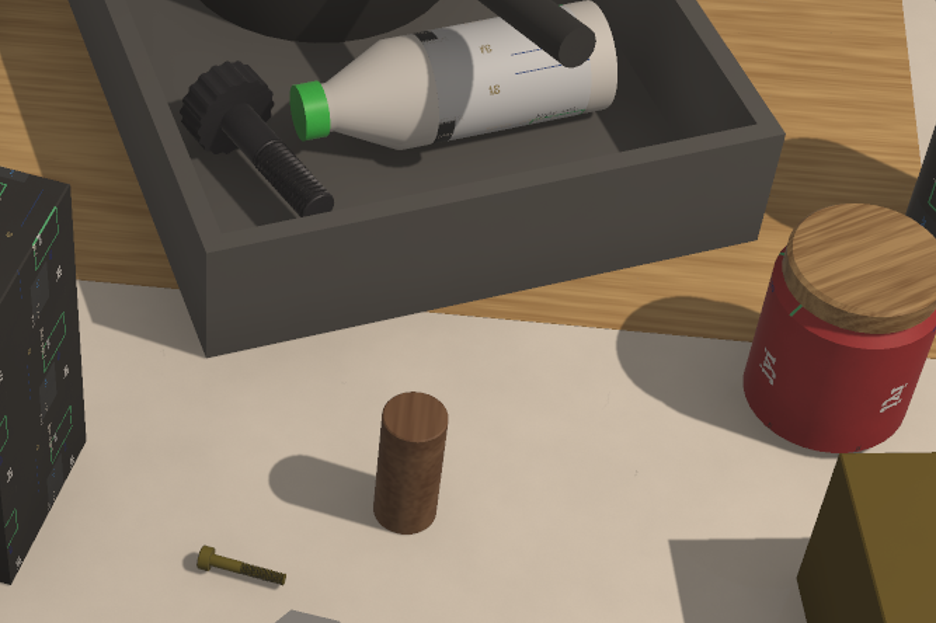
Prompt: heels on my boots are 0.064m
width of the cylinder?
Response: 0.029m

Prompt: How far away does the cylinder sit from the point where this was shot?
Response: 1m

